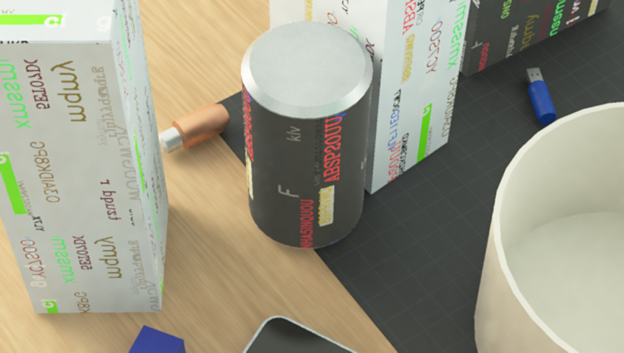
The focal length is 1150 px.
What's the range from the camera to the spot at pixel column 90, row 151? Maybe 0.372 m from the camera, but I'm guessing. 0.516 m.
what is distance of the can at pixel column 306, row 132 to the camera 0.567 m.
